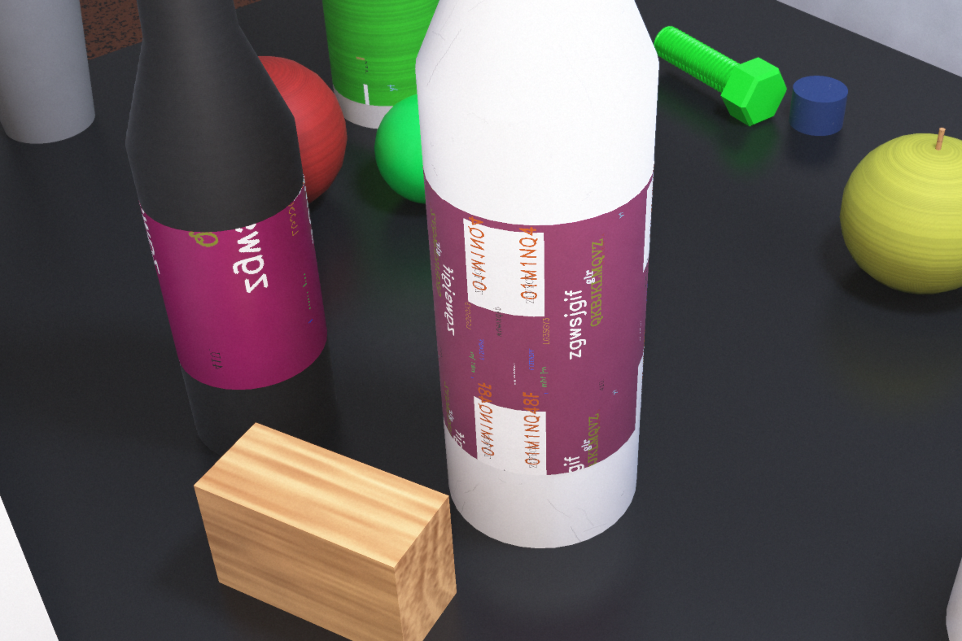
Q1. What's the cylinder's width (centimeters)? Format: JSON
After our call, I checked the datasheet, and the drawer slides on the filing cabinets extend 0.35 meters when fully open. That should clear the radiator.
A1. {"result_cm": 3}

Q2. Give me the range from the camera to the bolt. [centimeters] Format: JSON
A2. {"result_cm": 71.9}

